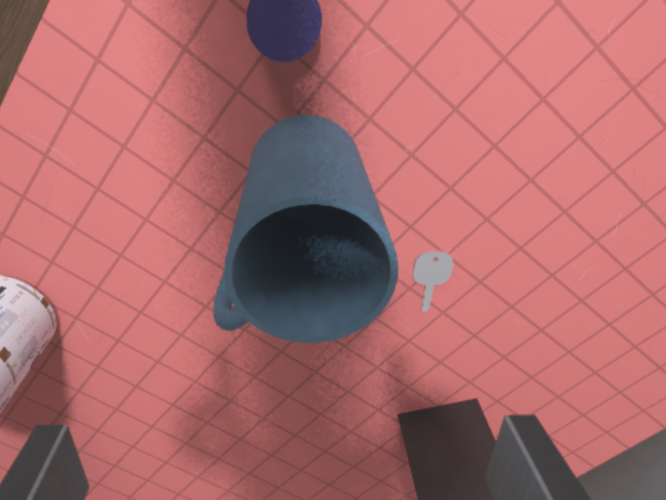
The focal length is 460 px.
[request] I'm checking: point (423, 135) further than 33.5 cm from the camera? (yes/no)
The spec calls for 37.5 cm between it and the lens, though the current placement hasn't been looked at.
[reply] No
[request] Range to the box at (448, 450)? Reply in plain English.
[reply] The range from the camera to the box at (448, 450) is 35 cm.
